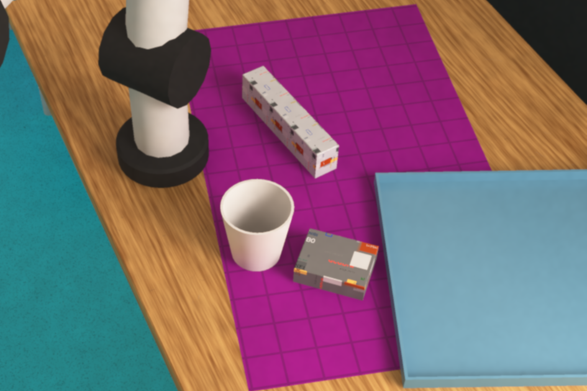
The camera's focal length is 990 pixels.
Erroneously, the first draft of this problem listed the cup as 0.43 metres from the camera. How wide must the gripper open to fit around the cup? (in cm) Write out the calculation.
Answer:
Distance from the camera ≈ 117.0 cm
Edges: (221, 214), (286, 234)
Apparent span = √((286 − 221)² + (234 − 214)²) = 68 px
Physical span = distance from the camera × apparent span / focal length = 117.0 × 68 / 990 = 8.0 cm
